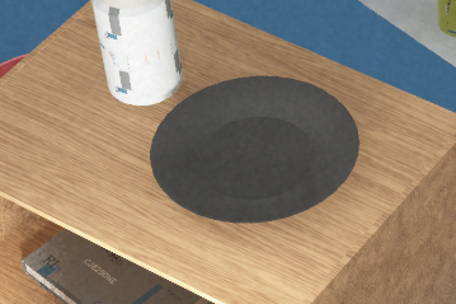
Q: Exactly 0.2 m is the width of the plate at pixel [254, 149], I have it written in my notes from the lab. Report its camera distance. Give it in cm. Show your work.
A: Physical span ≈ 20.0 cm (from the question)
Edges: (150, 150), (357, 150)
Span in pixels = 357 − 150 = 207 px
Focal length ≈ 2010 px
Distance = focal length × physical span ÷ span in pixels = 2010 × 20.0 ÷ 207 = 194.2 cm
